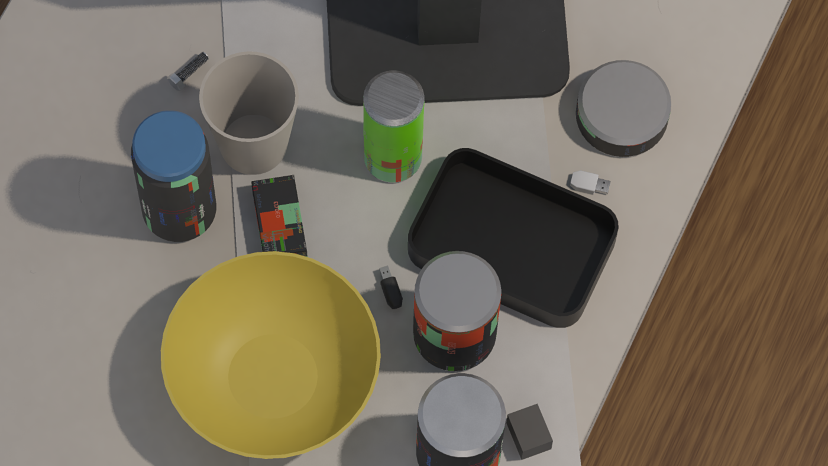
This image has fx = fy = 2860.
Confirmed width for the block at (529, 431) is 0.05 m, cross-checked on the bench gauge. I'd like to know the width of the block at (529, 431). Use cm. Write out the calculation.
Actual size = 5.0 cm (given)
Answer: 5.0 cm
